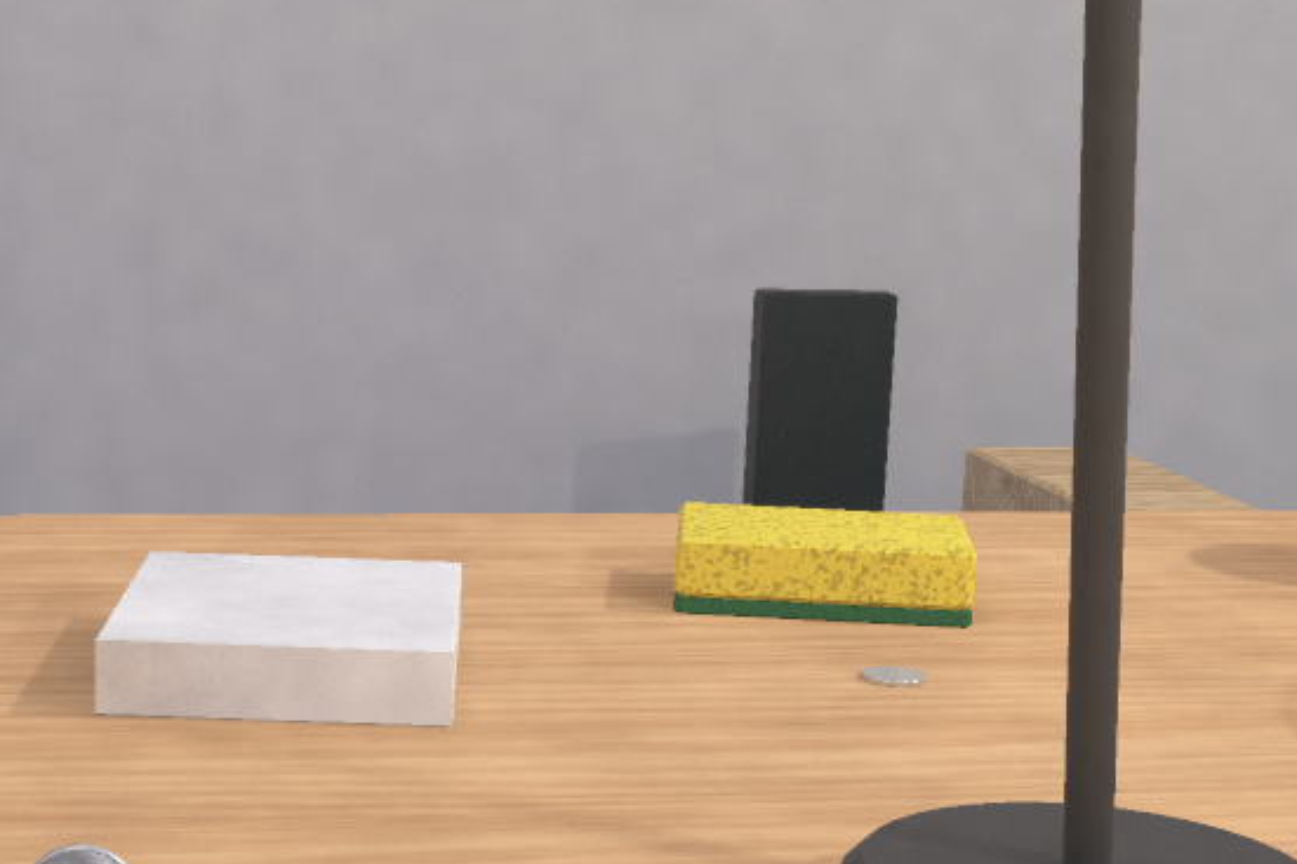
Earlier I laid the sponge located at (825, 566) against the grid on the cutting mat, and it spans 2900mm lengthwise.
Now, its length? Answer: 2900mm can't be right. It looks like about 105mm.
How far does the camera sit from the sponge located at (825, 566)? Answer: ~1000mm
